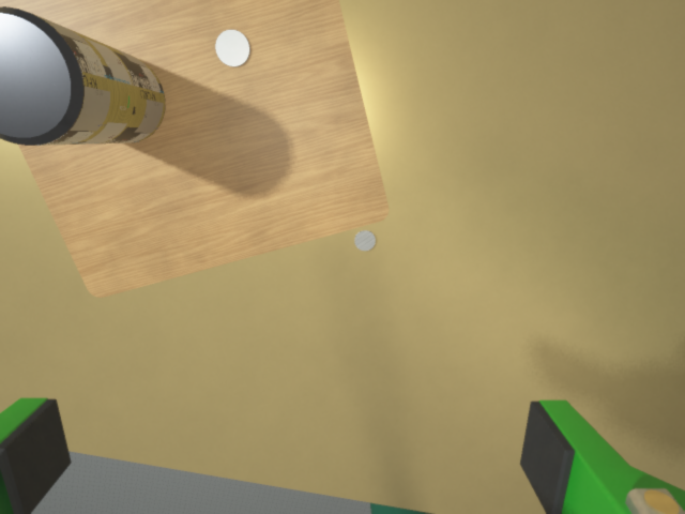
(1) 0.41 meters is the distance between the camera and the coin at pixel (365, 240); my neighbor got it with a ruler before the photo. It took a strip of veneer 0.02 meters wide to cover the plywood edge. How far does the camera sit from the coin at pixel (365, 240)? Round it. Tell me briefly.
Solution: Relative to the camera, the coin at pixel (365, 240) sits at a depth of 0.41 meters.
